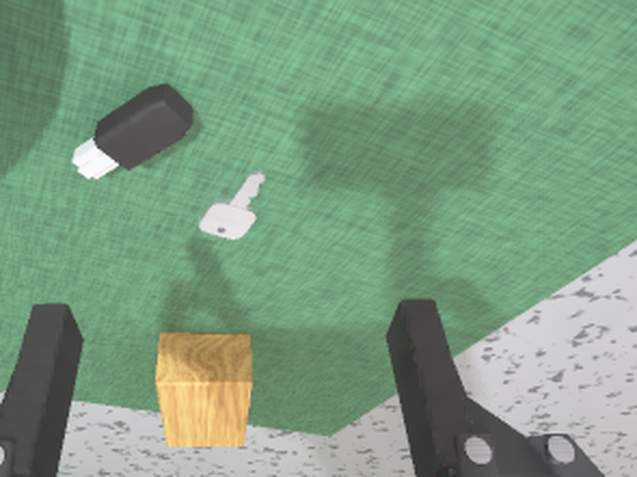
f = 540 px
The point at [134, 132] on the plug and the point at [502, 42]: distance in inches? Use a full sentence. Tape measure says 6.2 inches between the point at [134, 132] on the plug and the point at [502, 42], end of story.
The direct distance between the point at [134, 132] on the plug and the point at [502, 42] works out to 6.2 inches.
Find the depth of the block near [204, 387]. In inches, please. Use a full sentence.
Relative to the camera, the block near [204, 387] sits at a depth of 15 inches.
